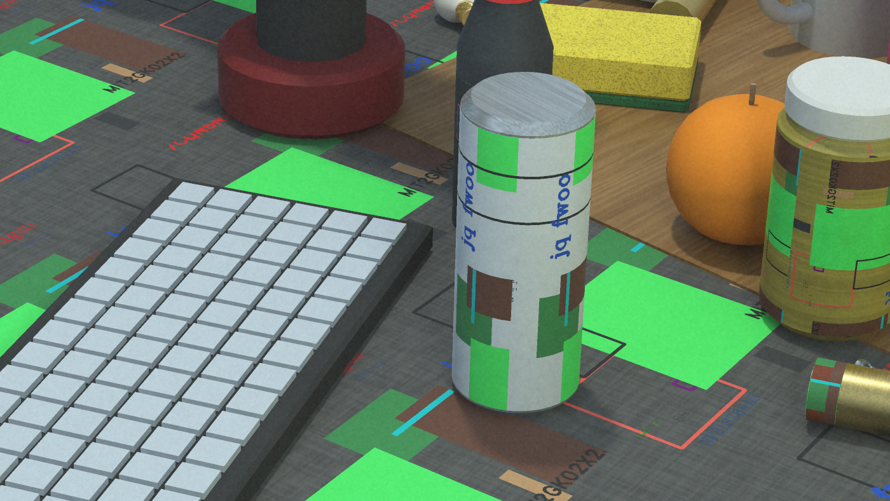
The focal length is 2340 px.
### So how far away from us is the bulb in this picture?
1284 millimeters

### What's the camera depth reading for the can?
914 millimeters

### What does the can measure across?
52 millimeters

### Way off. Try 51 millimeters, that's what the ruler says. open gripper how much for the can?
51 millimeters

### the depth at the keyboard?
949 millimeters

